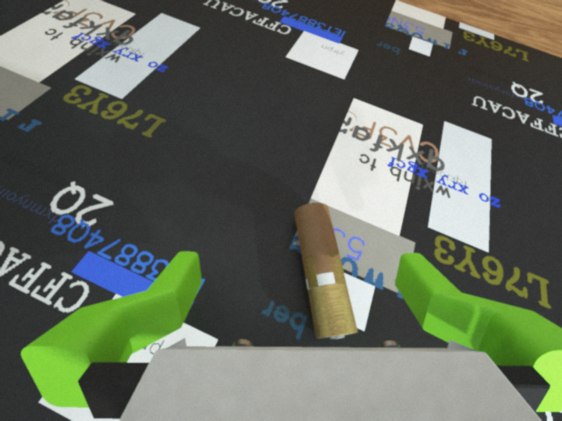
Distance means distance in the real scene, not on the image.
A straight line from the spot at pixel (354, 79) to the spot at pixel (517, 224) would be 174 millimeters long.
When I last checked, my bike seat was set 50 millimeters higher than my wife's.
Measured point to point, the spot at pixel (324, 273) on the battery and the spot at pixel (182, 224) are 89 millimeters apart.
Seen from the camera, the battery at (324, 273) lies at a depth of 131 millimeters.
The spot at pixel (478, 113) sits 235 millimeters from the camera.
